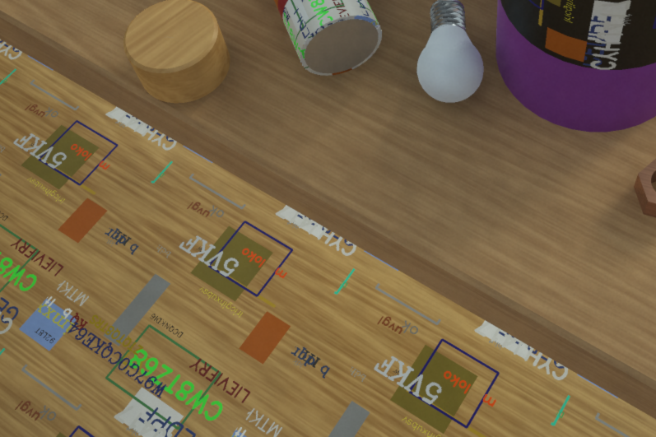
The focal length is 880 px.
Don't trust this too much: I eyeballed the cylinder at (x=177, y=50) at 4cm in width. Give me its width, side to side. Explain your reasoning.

Distance ≈ 32.9 cm
Edges: (135, 71), (220, 29)
Size in the image = √((220 - 135)² + (71 - 29)²) = 95 px
Actual size = distance × size in the image / focal length = 32.9 × 95 / 880 = 3.6 cm
